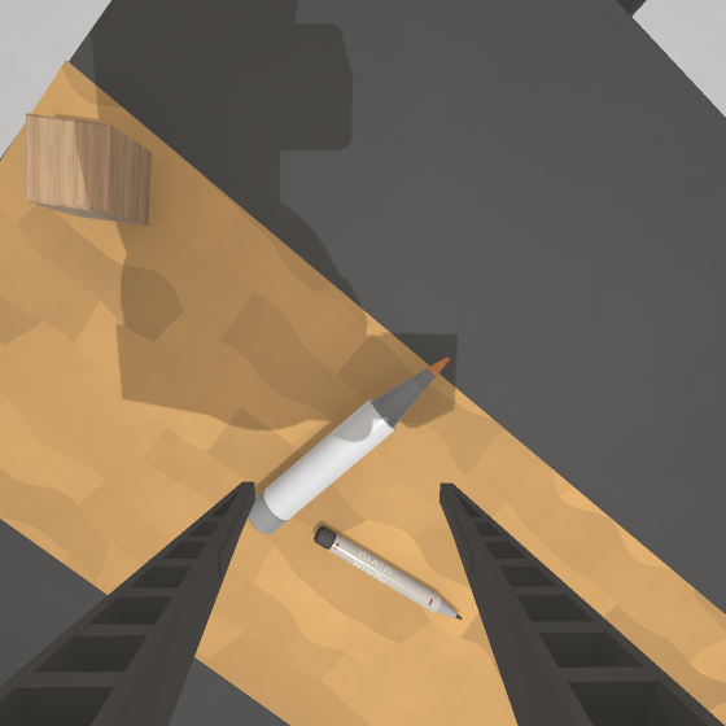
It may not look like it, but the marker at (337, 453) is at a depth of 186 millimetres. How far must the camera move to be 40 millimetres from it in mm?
146 millimetres

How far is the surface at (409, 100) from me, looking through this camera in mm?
181 millimetres

